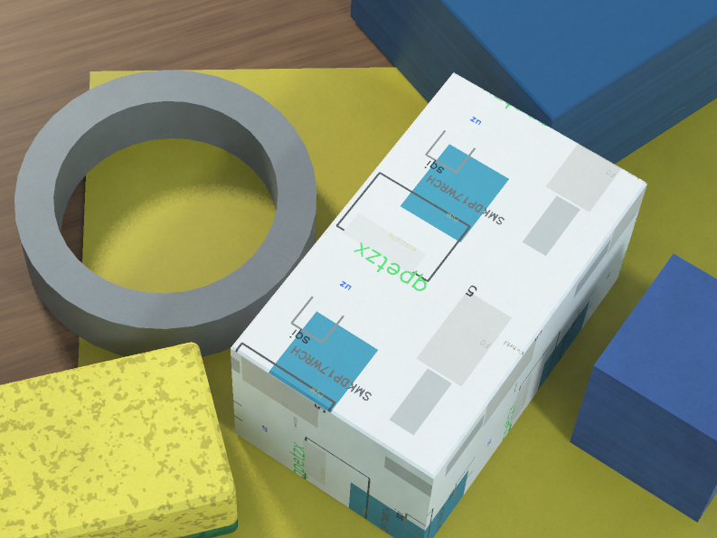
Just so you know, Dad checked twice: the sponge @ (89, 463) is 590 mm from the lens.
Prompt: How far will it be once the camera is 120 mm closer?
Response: 470 mm

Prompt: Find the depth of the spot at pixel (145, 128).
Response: 677 mm

